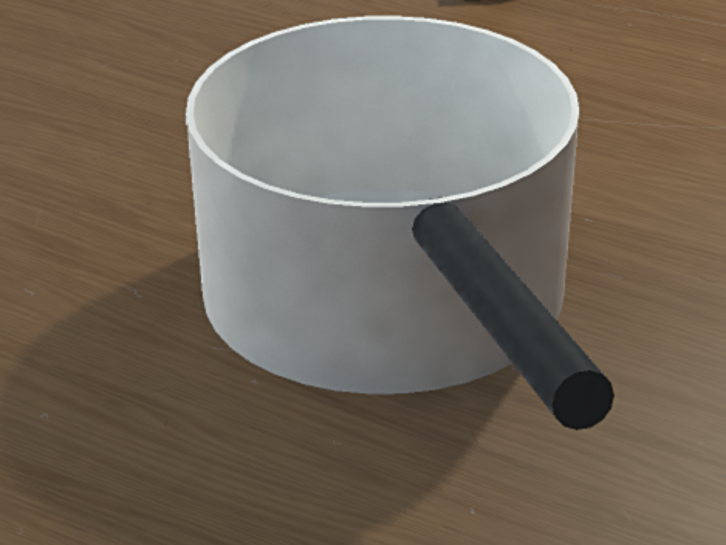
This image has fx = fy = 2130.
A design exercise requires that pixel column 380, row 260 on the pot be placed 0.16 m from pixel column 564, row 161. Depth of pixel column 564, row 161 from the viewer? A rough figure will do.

roughly 0.9 m

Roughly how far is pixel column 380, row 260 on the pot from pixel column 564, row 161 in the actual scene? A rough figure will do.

roughly 0.09 m

